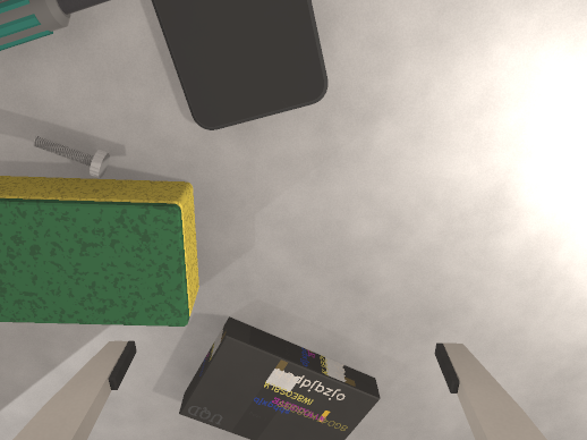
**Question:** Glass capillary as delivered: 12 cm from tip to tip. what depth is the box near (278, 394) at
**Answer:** 29 cm

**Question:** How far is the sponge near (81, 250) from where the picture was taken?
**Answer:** 22.3 cm

